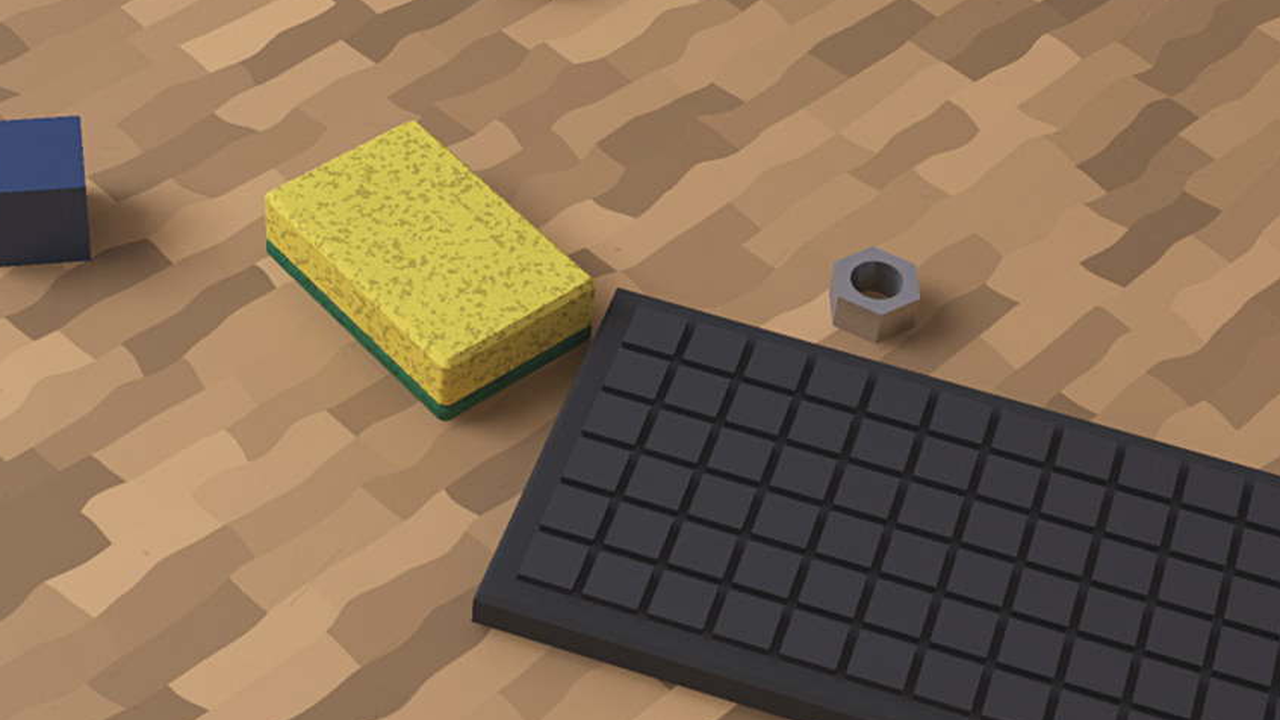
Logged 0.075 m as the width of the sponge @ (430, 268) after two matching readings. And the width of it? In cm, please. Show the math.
Real size = 7.5 cm (your figure)
So the width is 7.5 cm.
